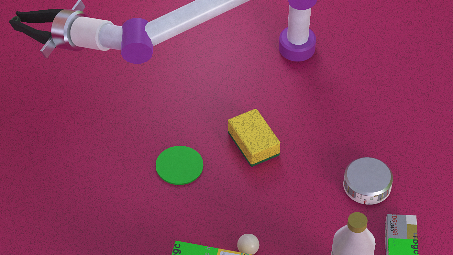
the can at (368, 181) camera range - 2.13 meters
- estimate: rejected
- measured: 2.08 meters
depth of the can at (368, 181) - 2.08 meters
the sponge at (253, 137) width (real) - 0.07 meters
